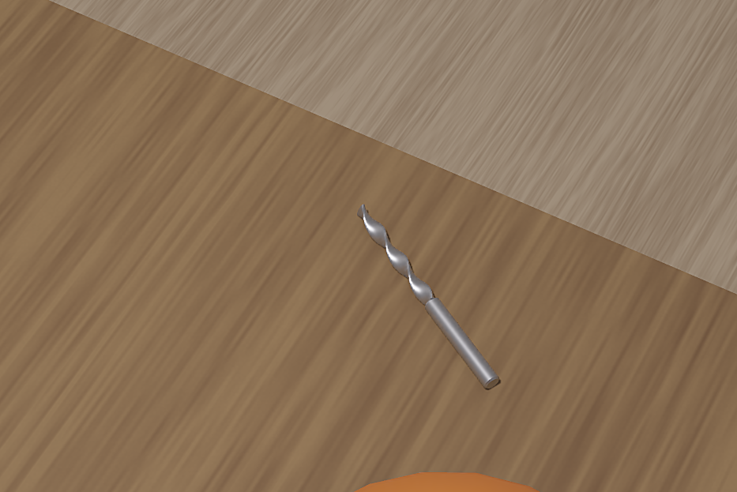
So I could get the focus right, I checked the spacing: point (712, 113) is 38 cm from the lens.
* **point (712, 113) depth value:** 38 cm
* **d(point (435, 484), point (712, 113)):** 14.9 cm
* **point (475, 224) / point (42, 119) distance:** 10.1 cm
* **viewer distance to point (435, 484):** 26.4 cm
